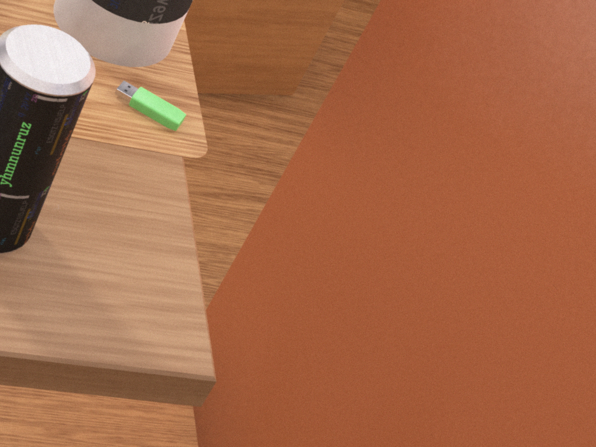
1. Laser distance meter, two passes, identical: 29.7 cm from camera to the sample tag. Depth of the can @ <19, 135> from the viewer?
70.6 cm
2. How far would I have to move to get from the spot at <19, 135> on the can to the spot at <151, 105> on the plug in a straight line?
20.7 cm
